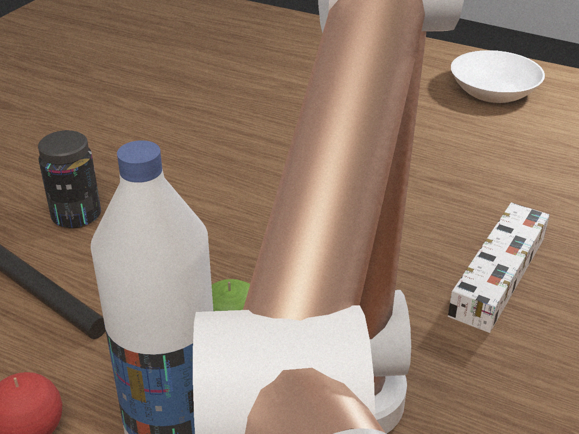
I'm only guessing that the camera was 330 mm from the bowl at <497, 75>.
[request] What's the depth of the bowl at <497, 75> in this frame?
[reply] The camera is 1320 mm from the bowl at <497, 75>.
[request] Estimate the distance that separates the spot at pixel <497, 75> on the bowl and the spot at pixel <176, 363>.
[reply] I get 874 mm.
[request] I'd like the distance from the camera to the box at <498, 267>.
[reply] Close to 890 mm.
